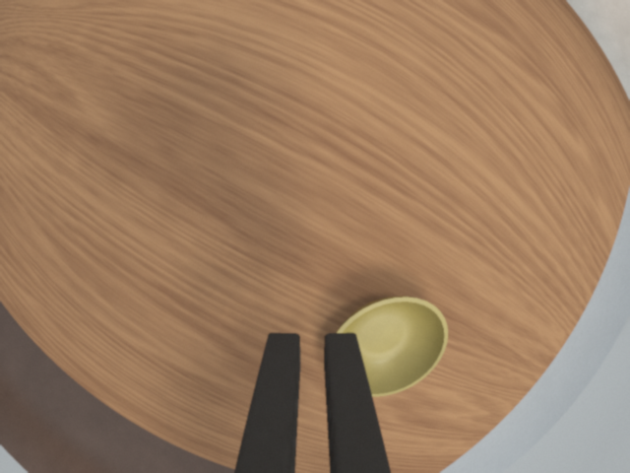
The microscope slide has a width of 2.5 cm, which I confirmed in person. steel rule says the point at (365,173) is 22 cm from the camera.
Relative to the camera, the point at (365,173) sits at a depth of 22 cm.
